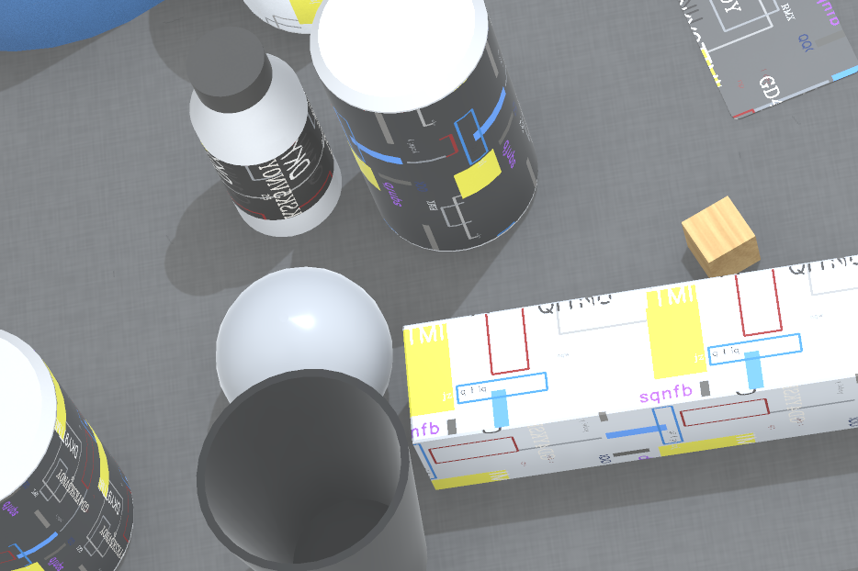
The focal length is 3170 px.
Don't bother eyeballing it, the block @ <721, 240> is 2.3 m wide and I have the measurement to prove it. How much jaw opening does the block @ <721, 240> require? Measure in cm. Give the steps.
2.3 m can't be right, so I'll go by the picture.
Depth ≈ 119.3 cm
Edge pixels: (694, 256), (747, 225)
Size in pixels = √((747 - 694)² + (256 - 225)²) = 61 px
Actual size = depth × size in pixels / focal length = 119.3 × 61 / 3170 = 2.3 cm
